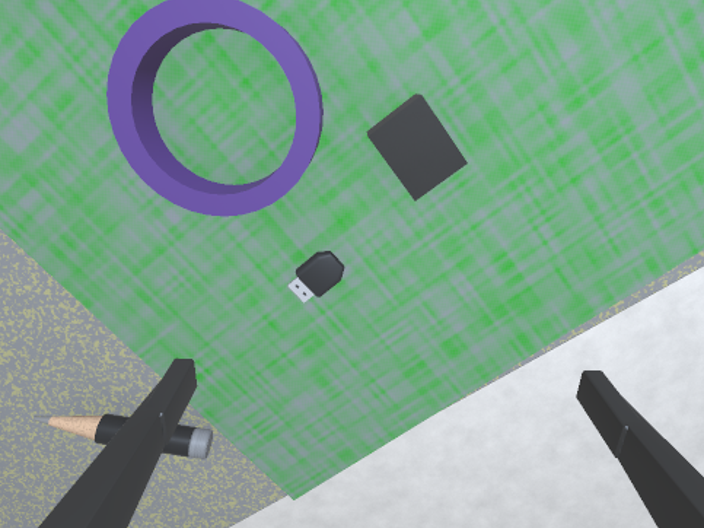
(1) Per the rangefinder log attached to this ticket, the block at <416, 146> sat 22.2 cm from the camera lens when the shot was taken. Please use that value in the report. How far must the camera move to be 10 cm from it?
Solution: 12.2 cm
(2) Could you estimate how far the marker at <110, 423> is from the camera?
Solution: ~29.6 cm
